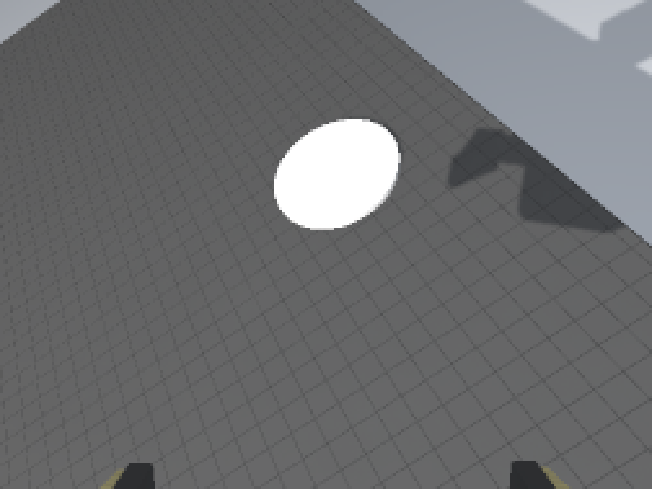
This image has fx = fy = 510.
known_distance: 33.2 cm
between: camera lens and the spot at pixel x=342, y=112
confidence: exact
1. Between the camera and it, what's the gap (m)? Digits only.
0.332
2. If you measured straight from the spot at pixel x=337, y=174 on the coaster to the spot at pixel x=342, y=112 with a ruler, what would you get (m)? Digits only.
0.053
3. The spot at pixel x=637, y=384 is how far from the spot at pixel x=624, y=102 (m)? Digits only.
0.926
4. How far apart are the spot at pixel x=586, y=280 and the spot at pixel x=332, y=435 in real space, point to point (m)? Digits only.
0.131
